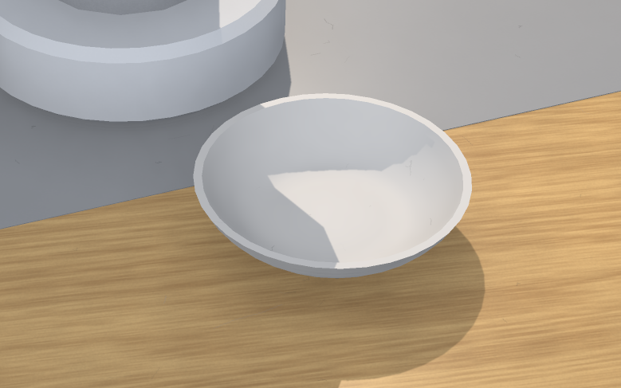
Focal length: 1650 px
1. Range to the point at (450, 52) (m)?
0.677 m
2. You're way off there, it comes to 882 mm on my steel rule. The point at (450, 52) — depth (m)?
0.882 m
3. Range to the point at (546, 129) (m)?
0.833 m
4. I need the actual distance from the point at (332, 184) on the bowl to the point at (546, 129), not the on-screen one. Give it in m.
0.121 m
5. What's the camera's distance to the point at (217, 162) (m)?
0.768 m
